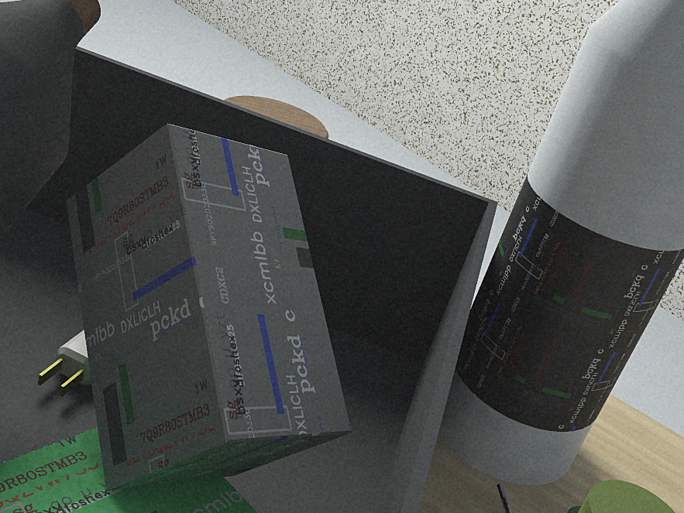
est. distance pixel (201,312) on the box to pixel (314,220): 21.9 cm
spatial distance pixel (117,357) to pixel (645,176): 23.9 cm
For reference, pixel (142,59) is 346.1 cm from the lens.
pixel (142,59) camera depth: 346.1 cm
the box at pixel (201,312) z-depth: 32.6 cm
